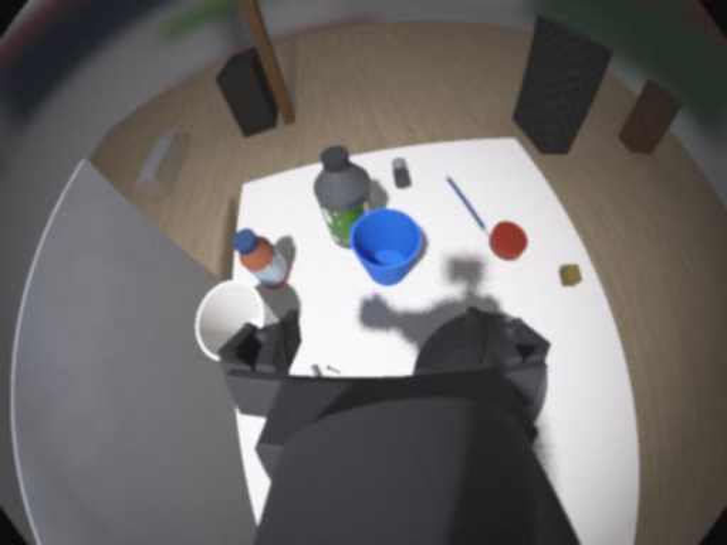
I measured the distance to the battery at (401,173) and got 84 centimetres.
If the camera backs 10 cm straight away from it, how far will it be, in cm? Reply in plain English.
That comes to 94 cm.
